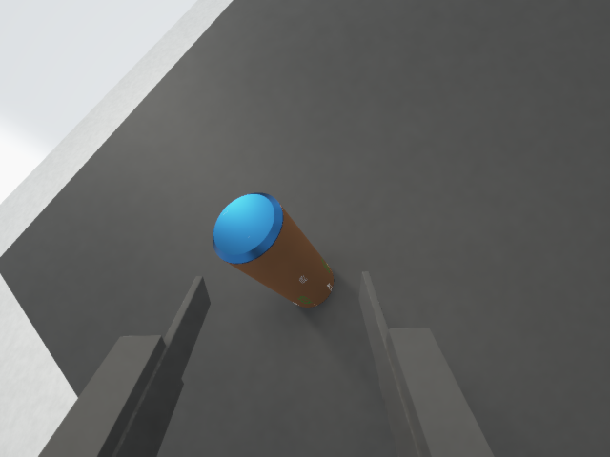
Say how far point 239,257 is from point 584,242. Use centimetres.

27 cm

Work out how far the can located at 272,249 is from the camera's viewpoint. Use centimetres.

16 cm

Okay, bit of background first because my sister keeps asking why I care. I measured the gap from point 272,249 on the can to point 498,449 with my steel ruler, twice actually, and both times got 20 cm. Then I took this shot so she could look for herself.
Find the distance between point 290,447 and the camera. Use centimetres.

21 cm

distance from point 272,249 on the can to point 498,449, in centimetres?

20 cm

